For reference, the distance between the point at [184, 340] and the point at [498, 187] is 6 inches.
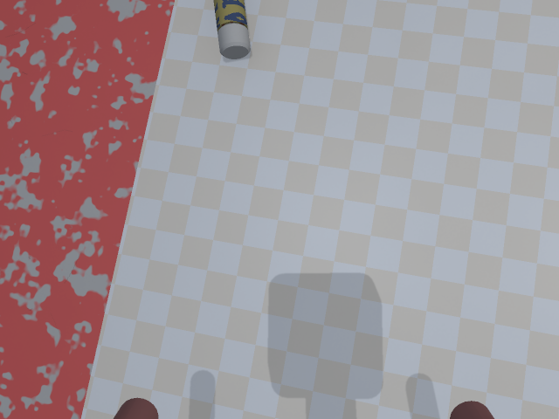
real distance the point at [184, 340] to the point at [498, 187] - 6 inches
